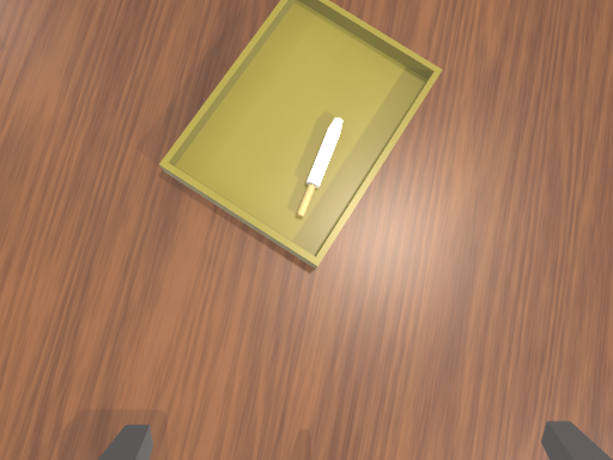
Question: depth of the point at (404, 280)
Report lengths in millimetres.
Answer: About 257 millimetres

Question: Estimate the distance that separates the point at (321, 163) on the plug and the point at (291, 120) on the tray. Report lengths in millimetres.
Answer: About 32 millimetres

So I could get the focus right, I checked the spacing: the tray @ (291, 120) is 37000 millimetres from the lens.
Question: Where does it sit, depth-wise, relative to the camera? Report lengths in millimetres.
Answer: I think there's been a mix-up: it looks like 266 millimetres, not 37000 millimetres.

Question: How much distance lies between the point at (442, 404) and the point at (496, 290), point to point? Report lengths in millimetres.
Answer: About 66 millimetres

